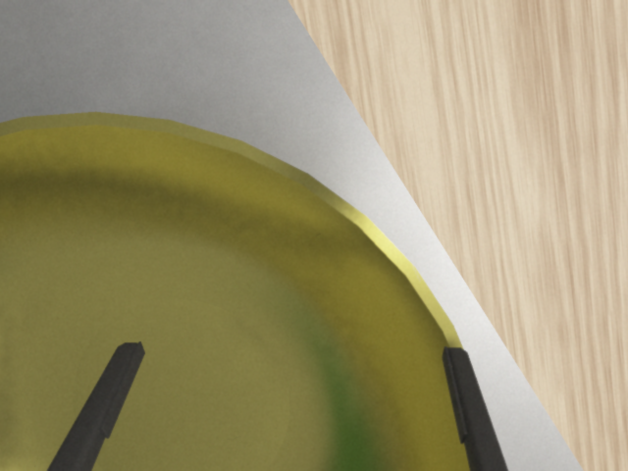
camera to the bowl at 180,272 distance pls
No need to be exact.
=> Approximately 16 centimetres.
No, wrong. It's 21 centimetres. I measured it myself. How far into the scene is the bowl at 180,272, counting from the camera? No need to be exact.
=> 21 centimetres.
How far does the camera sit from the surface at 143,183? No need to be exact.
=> Approximately 18 centimetres.
